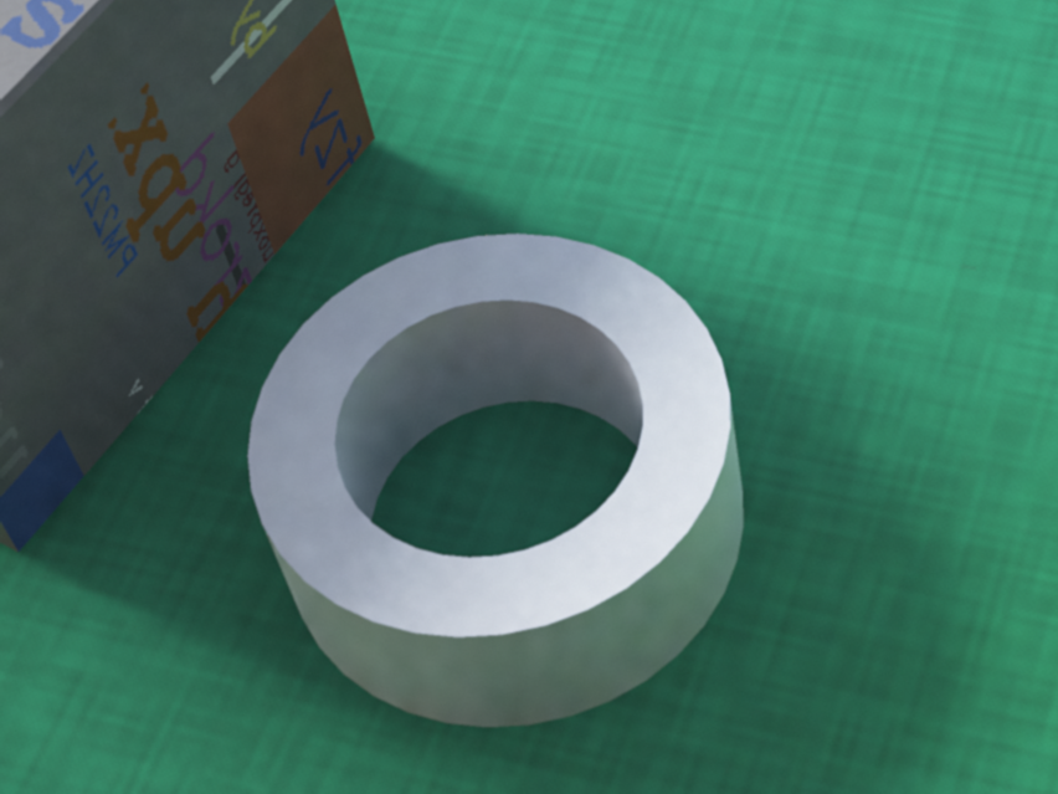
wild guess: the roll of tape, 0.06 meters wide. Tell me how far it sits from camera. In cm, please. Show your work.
Actual size ≈ 4.8 cm
Opposite edges: (276, 555), (730, 404)
Apparent size = √((730 − 276)² + (555 − 404)²) = 478 px
Focal length ≈ 2550 px
Distance from the camera = focal length × actual size / apparent size = 2550 × 4.8 / 478 = 25.6 cm
